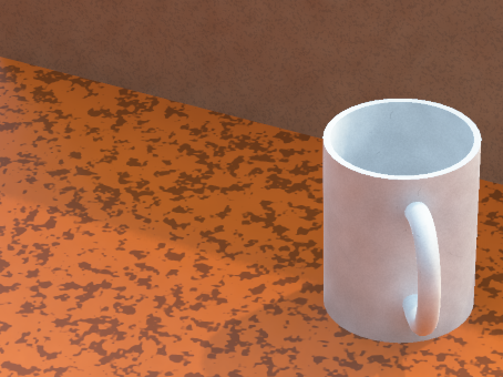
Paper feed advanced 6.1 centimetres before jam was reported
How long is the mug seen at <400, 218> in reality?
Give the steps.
Depth ≈ 98.6 cm
Edge pixels: (402, 99), (402, 342)
Size in pixels = 342 − 99 = 243 px
Focal length ≈ 2200 px
Actual size = depth × size in pixels / focal length = 98.6 × 243 / 2200 = 10.9 cm
